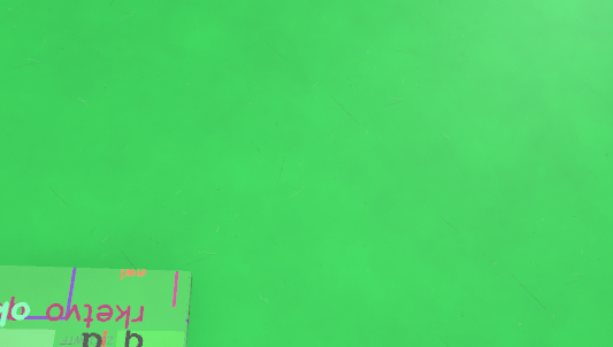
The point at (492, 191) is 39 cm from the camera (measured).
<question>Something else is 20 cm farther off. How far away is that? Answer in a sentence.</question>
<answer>That would be 59 cm.</answer>
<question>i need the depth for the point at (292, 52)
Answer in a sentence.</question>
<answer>Relative to the camera, the point at (292, 52) sits at a depth of 41.2 cm.</answer>
